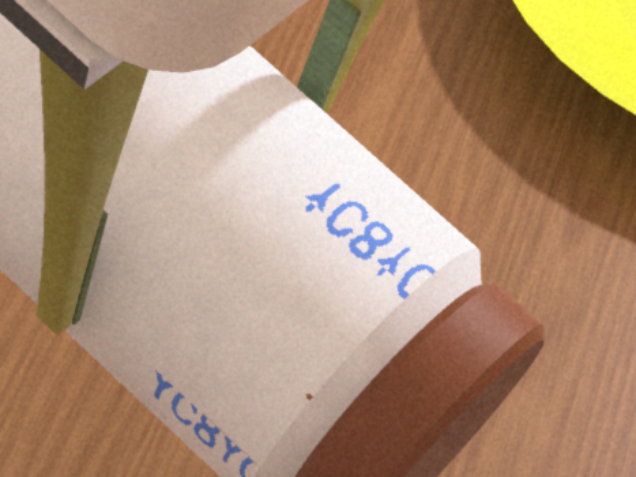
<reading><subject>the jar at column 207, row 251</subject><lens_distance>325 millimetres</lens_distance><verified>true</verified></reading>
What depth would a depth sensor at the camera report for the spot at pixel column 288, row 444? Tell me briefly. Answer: 325 millimetres.
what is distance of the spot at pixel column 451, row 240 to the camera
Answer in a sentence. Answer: The camera is 337 millimetres from the spot at pixel column 451, row 240.
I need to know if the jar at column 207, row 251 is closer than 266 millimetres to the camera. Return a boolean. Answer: False
